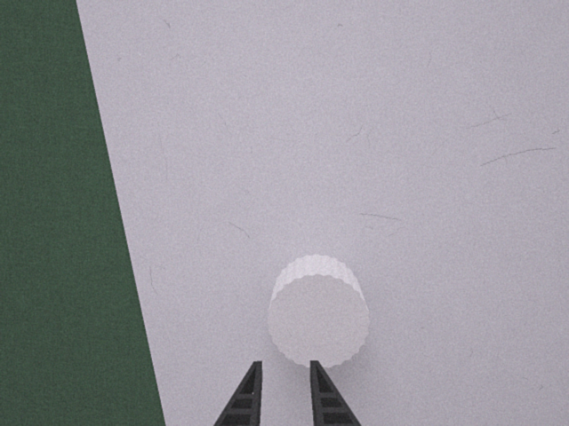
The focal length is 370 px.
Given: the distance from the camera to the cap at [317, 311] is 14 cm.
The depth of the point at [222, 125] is 15.4 cm.
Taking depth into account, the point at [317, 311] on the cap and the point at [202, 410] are 8.9 cm apart.
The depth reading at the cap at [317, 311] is 14 cm.
